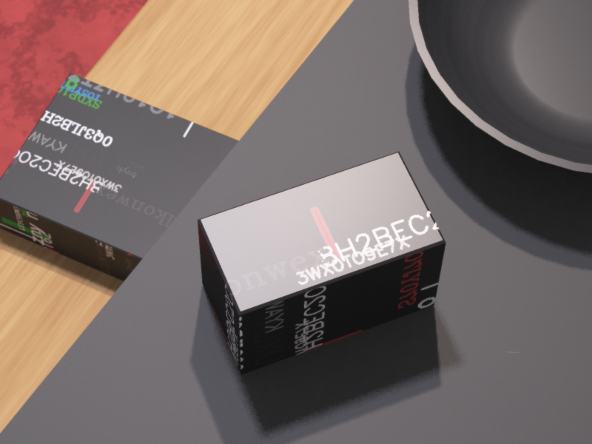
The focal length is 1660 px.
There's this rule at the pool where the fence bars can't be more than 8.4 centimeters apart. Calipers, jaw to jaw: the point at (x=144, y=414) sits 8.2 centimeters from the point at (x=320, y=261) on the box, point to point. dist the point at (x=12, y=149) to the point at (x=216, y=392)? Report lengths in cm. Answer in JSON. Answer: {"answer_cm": 163.1}
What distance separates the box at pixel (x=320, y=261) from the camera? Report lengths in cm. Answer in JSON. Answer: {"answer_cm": 53.9}
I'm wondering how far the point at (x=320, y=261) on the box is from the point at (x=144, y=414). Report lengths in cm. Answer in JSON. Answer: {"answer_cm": 8.2}
